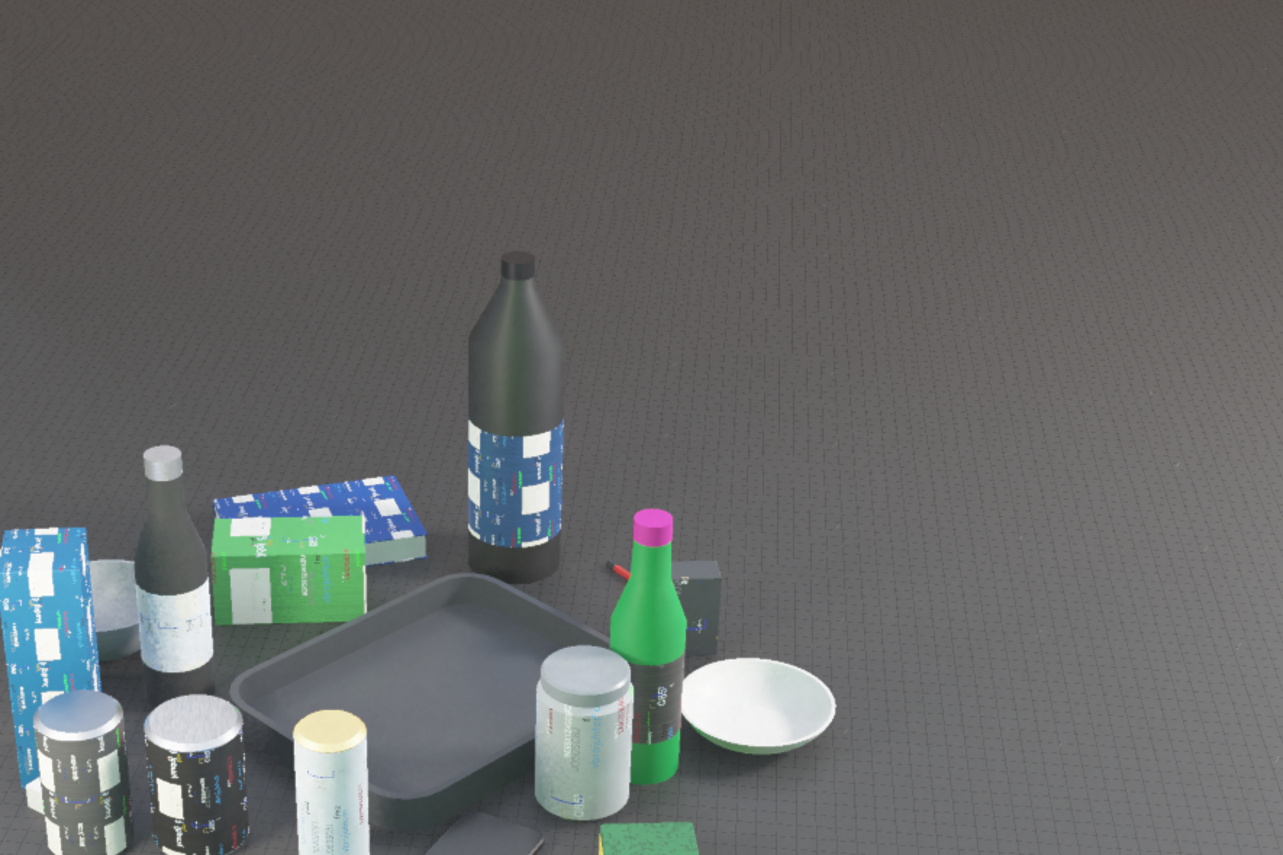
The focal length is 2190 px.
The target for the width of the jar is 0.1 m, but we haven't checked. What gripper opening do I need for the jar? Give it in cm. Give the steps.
Distance from the camera ≈ 170.5 cm
Edges: (537, 732), (631, 734)
Size in pixels = √((631 − 537)² + (734 − 732)²) = 94 px
Real size = distance from the camera × size in pixels / focal length = 170.5 × 94 / 2190 = 7.3 cm
